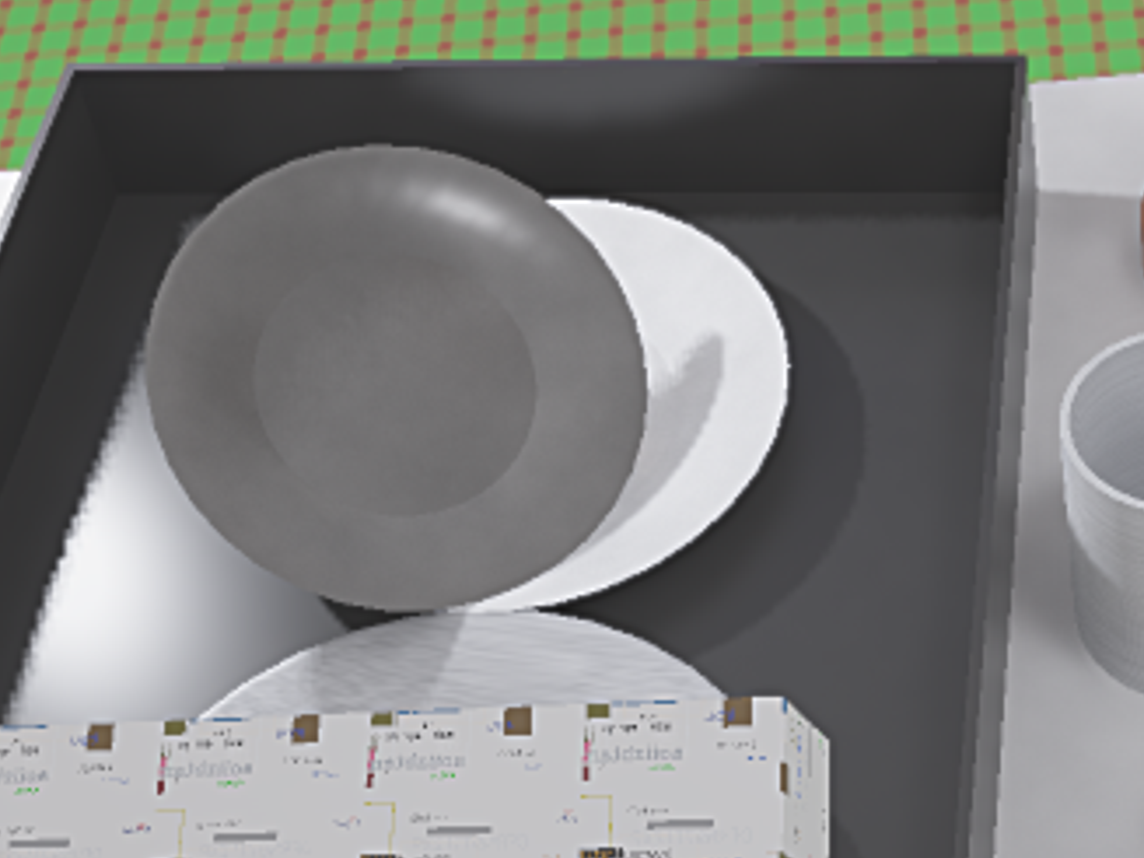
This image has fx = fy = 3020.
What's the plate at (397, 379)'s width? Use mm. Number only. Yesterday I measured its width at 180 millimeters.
180
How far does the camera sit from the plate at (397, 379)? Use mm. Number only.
1103
